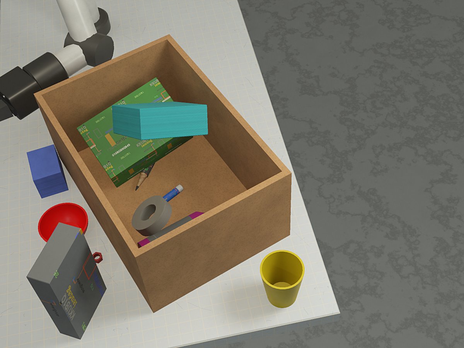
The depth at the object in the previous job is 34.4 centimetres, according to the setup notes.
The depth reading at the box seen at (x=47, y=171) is 116.6 centimetres.
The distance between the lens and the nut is 111.5 centimetres.
